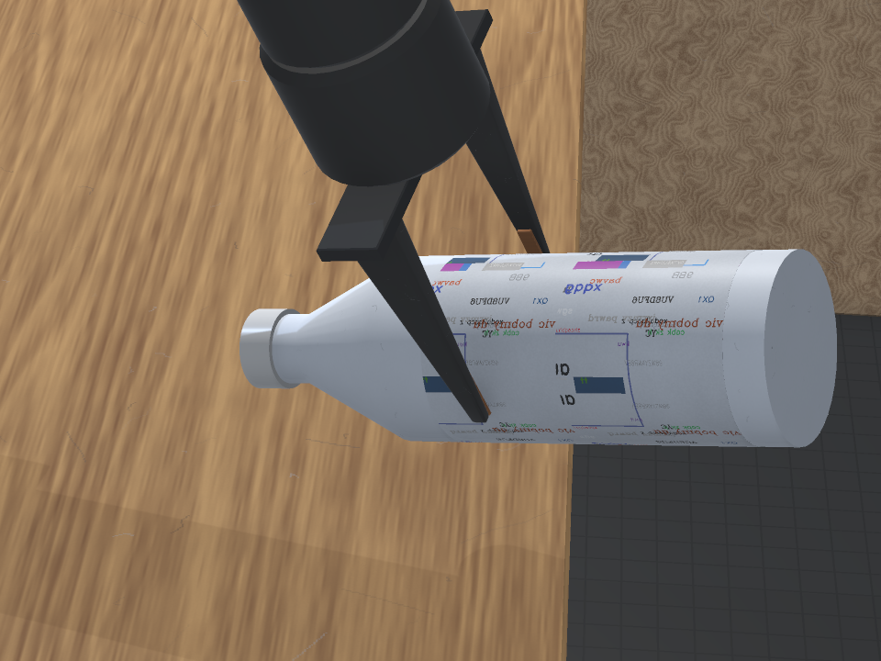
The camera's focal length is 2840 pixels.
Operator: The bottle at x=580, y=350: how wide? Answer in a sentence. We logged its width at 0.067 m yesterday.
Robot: Width-wise, the bottle at x=580, y=350 comes in at 0.067 m.
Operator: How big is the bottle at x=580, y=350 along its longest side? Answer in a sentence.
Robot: Along its longest axis, the bottle at x=580, y=350 measures 0.225 m.
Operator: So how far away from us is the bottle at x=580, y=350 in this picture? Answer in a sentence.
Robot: The range from the camera to the bottle at x=580, y=350 is 0.978 m.
